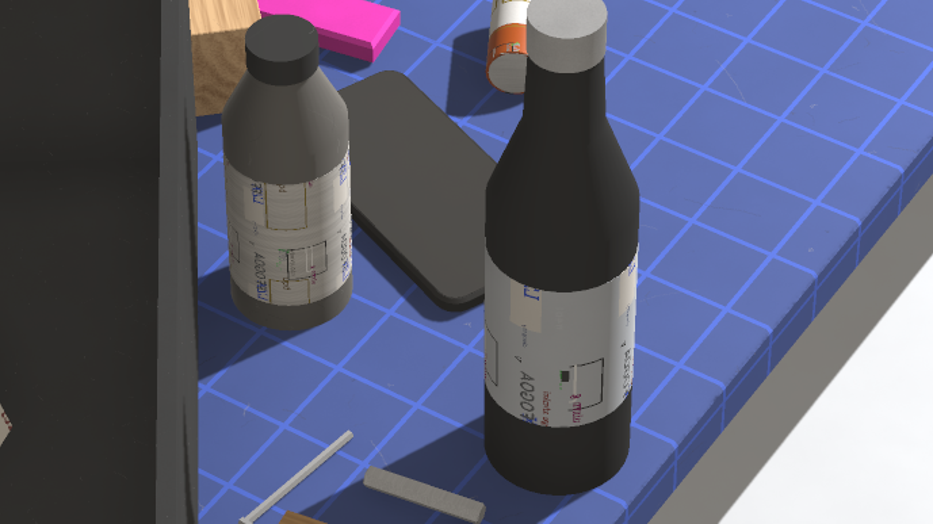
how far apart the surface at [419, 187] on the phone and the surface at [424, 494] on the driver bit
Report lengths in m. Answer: 0.18 m
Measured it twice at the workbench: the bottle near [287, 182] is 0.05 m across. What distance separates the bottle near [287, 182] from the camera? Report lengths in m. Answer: 1.52 m
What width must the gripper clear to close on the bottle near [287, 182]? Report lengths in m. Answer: 0.05 m
